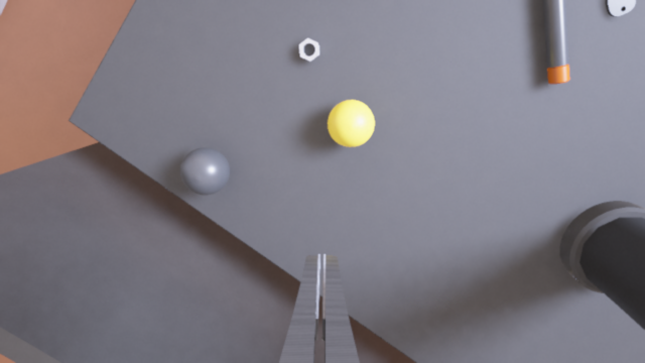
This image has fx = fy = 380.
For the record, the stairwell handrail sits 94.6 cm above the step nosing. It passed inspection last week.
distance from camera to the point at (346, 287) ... 39.6 cm
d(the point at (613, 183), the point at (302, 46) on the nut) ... 31 cm
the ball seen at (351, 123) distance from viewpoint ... 30.6 cm
